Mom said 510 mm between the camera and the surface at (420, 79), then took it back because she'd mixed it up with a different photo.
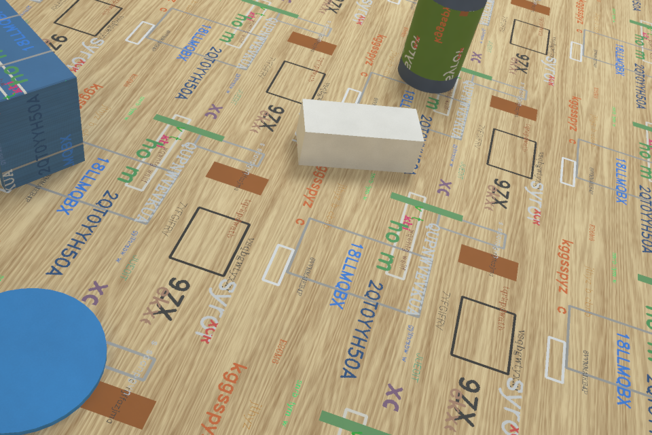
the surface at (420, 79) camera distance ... 665 mm
